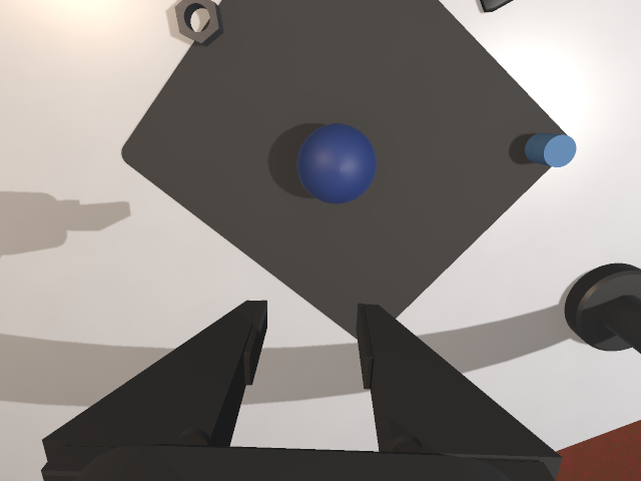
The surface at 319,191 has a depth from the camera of 315 mm.
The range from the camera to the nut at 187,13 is 319 mm.
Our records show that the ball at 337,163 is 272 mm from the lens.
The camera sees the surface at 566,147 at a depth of 298 mm.
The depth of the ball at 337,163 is 272 mm.
